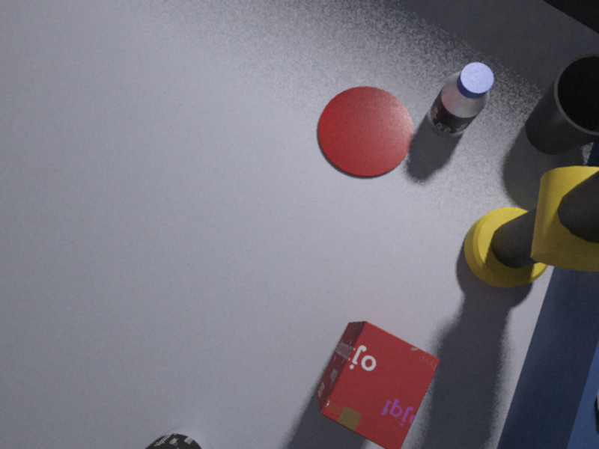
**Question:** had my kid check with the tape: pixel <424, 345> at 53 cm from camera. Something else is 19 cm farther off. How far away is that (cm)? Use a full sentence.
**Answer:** It works out to 72 cm.

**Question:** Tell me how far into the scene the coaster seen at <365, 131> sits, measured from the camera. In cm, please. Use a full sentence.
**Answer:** The depth of the coaster seen at <365, 131> is 56.9 cm.

